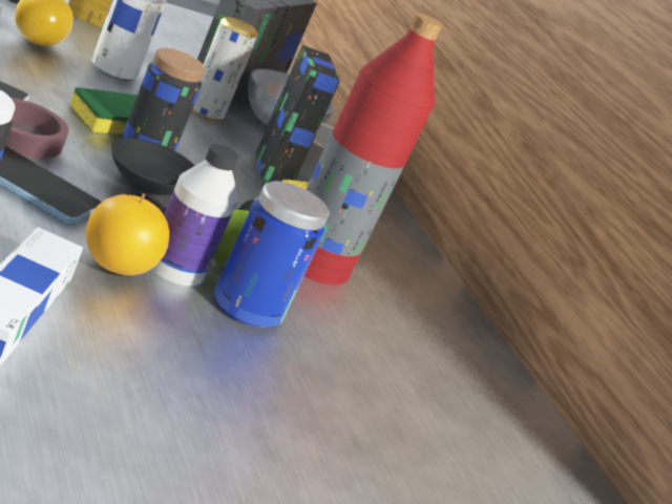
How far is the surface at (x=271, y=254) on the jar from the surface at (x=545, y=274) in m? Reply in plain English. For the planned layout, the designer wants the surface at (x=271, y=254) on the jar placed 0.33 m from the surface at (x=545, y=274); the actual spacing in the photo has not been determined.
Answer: The distance is about 0.376 m.
